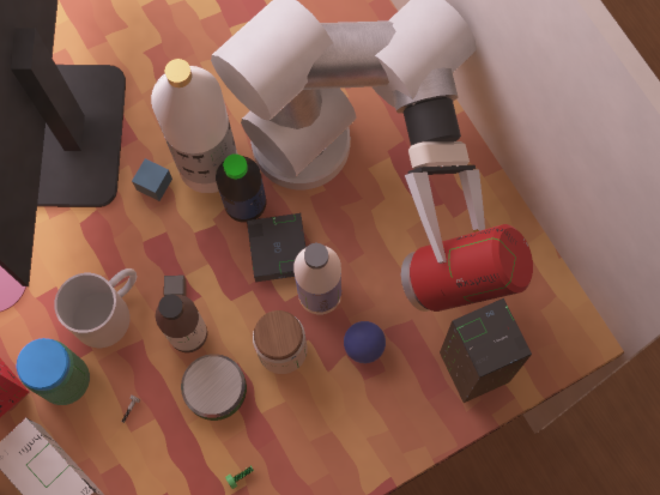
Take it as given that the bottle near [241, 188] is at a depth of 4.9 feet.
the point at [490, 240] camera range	4.5 feet.
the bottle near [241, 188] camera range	4.9 feet.
